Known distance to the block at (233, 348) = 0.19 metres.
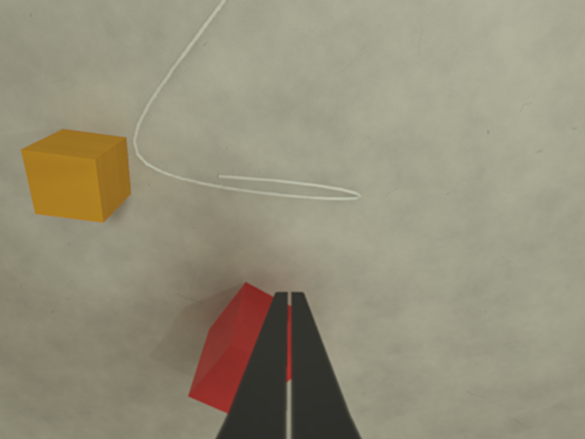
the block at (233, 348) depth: 0.19 metres.
